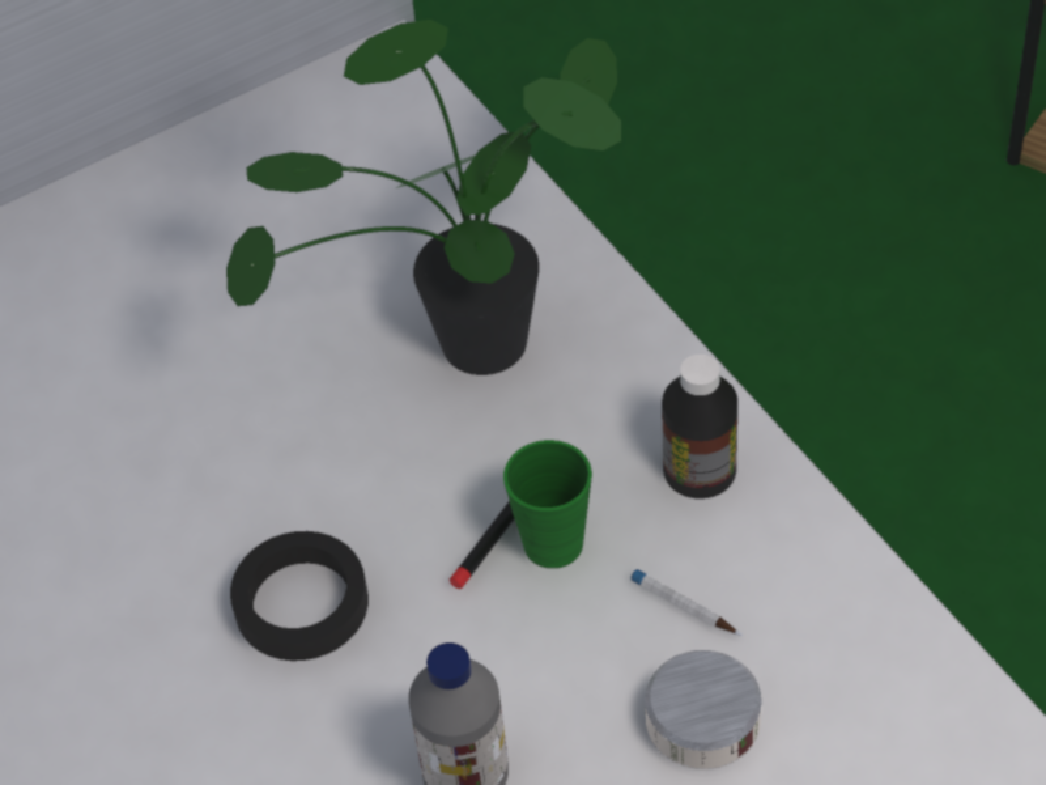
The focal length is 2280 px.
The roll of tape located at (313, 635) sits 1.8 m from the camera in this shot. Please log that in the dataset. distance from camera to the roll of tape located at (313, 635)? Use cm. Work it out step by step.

Depth = 180.0 cm (given)
So the depth is 180.0 cm.
